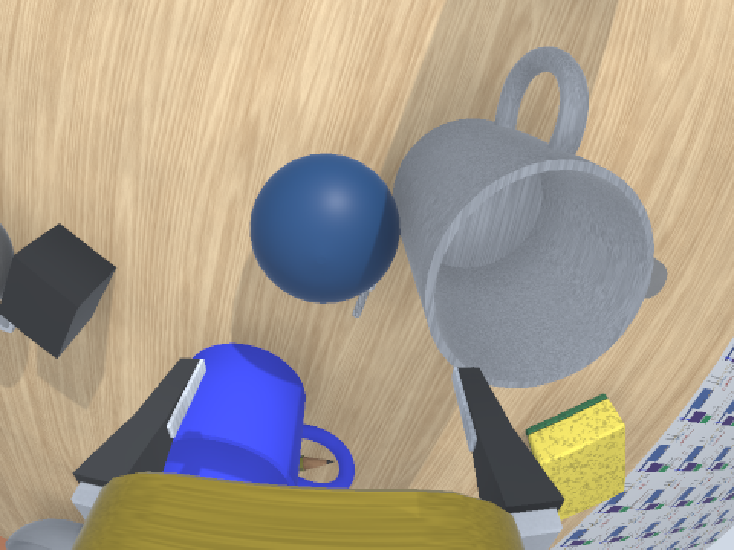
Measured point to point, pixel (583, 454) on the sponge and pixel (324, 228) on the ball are 25.6 centimetres apart.
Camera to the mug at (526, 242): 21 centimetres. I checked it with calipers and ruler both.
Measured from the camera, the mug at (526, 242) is 21 centimetres away.
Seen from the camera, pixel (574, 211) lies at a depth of 17 centimetres.
